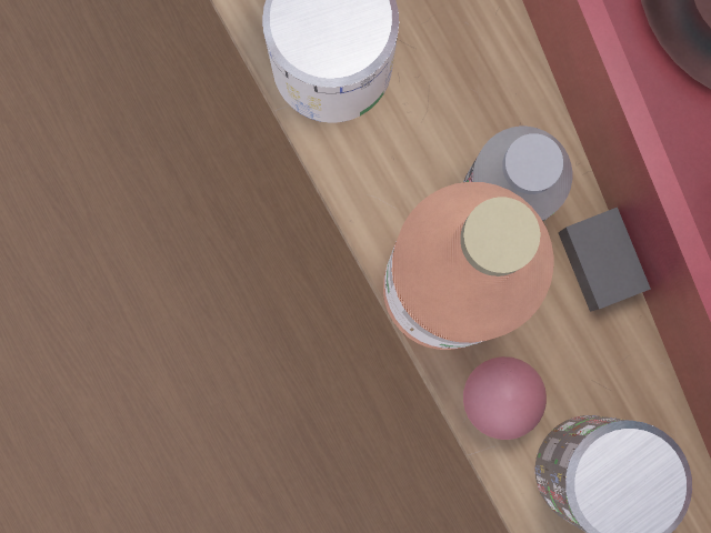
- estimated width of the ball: 47mm
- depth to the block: 807mm
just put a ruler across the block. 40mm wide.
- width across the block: 40mm
